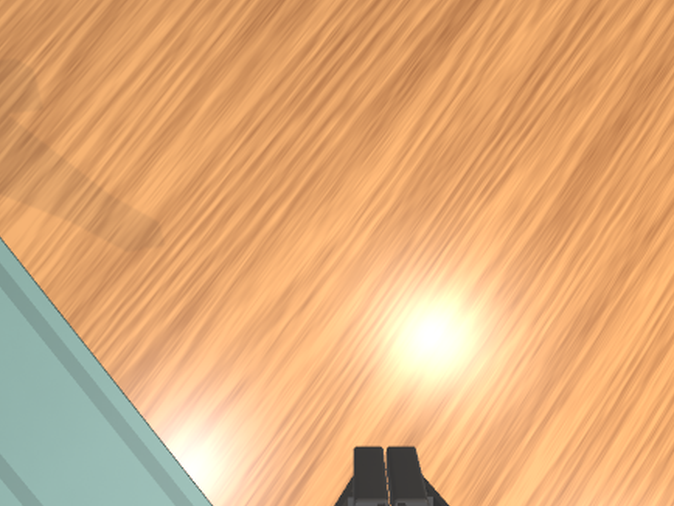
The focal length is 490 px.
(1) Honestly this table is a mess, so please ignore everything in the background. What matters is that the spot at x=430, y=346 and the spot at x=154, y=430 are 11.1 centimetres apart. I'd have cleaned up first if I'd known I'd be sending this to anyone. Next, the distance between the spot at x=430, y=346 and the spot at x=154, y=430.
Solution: 11.1 centimetres
